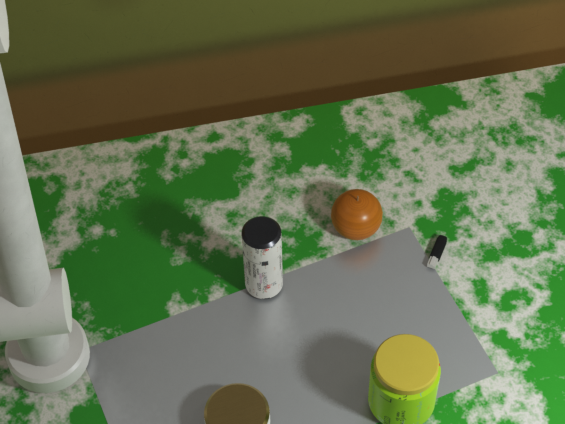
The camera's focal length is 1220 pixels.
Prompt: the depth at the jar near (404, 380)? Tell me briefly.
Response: It's 1.52m away.

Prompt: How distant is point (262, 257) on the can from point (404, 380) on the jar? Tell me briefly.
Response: Around 0.26m, point to point.

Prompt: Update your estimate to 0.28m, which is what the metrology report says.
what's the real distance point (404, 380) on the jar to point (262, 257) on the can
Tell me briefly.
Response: Using the given value, 0.28m.

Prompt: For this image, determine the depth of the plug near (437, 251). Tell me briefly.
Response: The camera is 1.91m from the plug near (437, 251).

